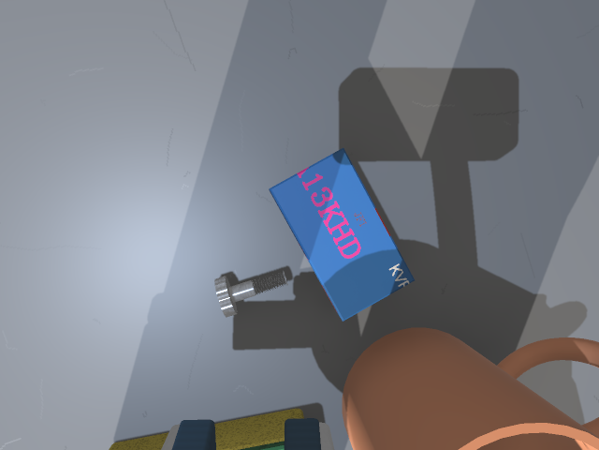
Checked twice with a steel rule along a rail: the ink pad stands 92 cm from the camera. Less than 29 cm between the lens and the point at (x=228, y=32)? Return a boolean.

True

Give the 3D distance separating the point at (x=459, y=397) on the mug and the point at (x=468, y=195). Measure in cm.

approx 12 cm

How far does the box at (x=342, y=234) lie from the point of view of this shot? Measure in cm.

Around 23 cm.

